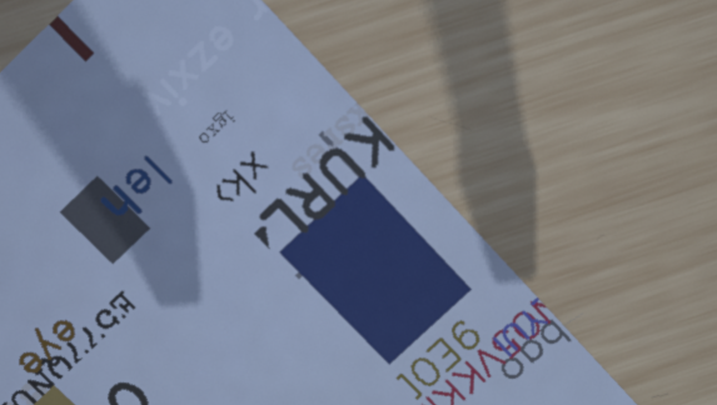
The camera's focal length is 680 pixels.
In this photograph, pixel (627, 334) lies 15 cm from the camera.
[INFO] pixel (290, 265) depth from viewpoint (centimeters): 15
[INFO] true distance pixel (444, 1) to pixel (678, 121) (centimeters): 6
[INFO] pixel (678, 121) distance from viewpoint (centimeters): 14
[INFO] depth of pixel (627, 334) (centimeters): 15
